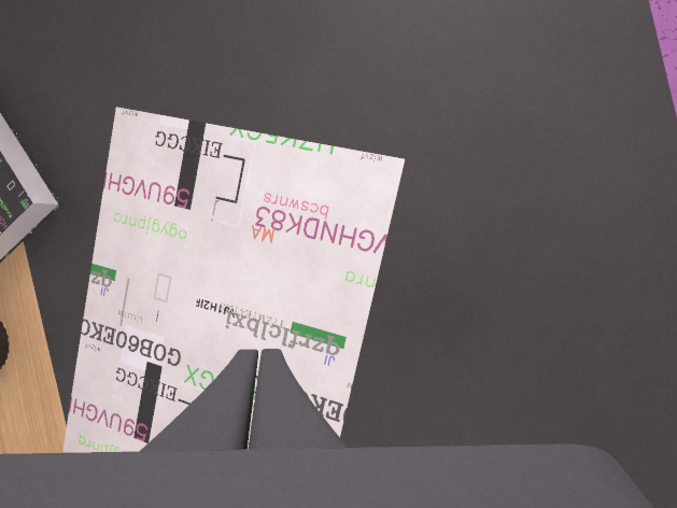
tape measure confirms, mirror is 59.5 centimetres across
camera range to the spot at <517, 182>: 27.1 centimetres
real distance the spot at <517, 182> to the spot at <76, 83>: 31.2 centimetres
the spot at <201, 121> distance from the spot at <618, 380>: 29.8 centimetres
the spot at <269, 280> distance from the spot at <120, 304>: 12 centimetres
